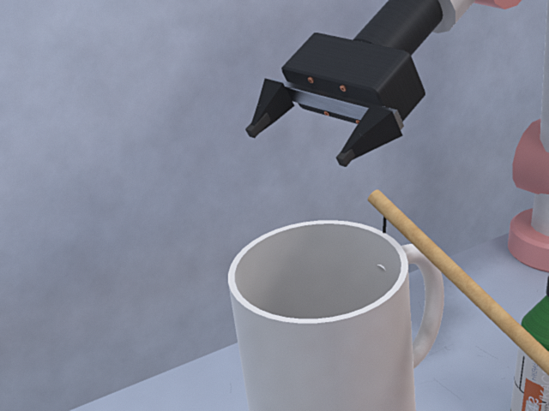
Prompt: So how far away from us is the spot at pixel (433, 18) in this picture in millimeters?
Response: approximately 852 mm

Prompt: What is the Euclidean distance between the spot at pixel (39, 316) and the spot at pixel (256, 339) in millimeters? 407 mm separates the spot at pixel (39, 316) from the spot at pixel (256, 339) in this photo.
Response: 407 mm

